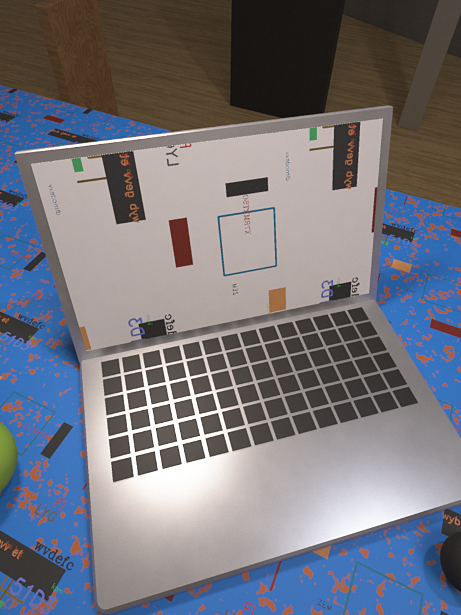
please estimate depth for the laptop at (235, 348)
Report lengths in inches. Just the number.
16.4

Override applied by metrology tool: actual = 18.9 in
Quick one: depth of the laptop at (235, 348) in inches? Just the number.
18.9

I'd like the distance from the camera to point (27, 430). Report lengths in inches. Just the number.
17

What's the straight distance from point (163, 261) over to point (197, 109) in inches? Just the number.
86.4

